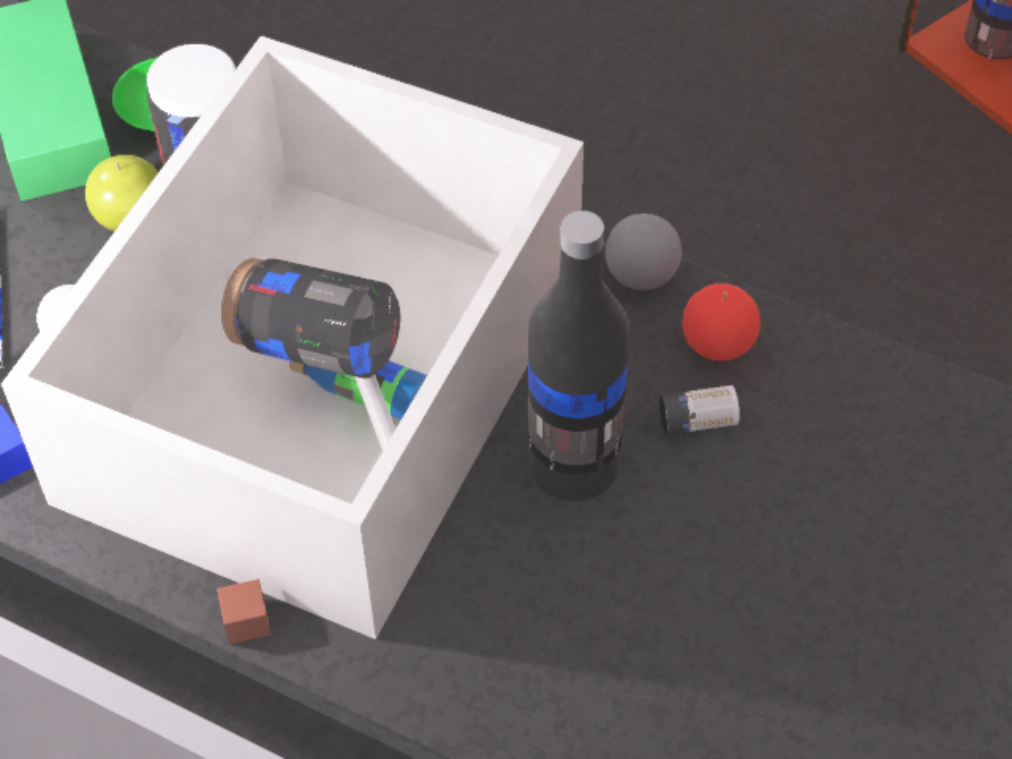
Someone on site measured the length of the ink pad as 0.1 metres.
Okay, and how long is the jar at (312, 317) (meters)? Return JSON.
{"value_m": 0.14}
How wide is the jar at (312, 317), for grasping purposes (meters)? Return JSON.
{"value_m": 0.08}
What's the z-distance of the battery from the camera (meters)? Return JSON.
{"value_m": 1.58}
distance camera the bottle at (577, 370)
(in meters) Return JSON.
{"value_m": 1.42}
